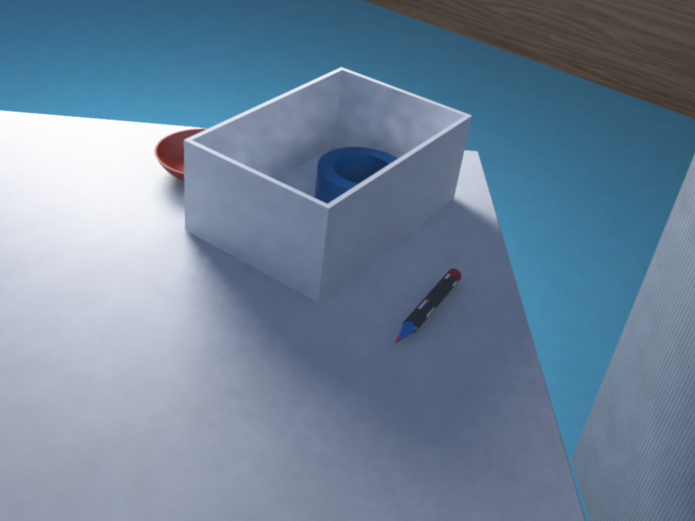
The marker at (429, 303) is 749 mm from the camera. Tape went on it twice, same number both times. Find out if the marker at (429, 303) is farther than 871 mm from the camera No
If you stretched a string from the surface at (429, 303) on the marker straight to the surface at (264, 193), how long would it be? 181 mm
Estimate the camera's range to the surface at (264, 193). 734 mm
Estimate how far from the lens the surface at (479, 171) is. 993 mm
